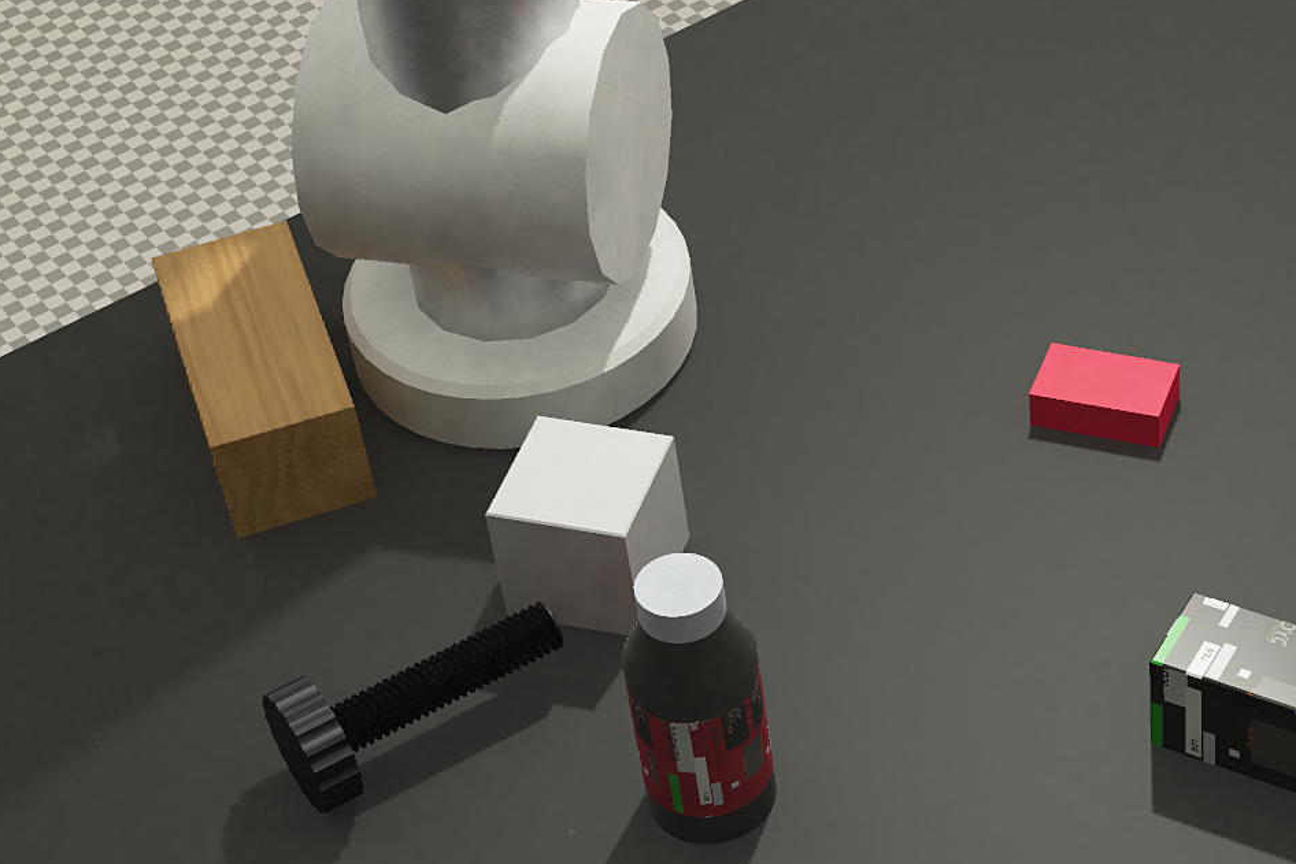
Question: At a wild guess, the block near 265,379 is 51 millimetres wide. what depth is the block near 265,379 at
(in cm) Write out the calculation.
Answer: Physical span ~ 5.8 cm
Edges: (193, 399), (335, 355)
Span in pixels = sqrt((335 - 193)**2 + (399 - 355)**2) = 149 px
Focal length ~ 3180 px
Depth = focal length * physical span / span in pixels = 3180 * 5.8 / 149 = 123.8 cm
